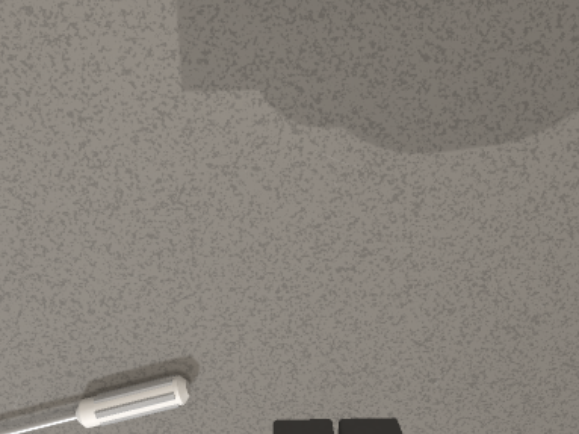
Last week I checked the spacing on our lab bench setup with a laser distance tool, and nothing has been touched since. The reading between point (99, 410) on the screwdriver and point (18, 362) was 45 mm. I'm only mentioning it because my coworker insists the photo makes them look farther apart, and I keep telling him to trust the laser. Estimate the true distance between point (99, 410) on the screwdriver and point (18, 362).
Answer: 45 mm
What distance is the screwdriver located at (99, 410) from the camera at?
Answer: 325 mm
